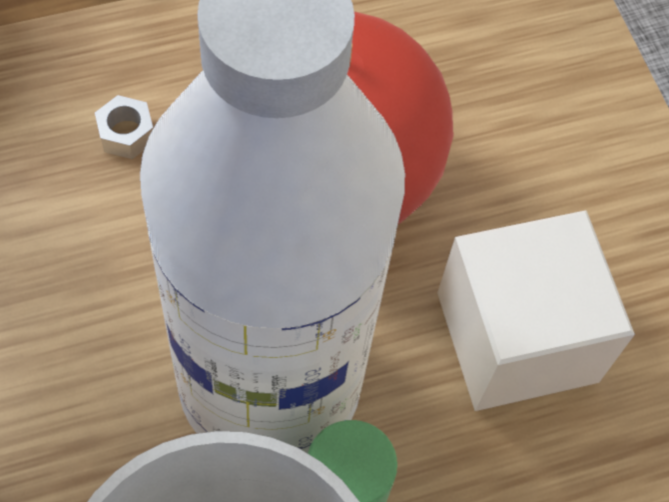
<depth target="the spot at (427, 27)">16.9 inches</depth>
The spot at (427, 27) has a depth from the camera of 16.9 inches.
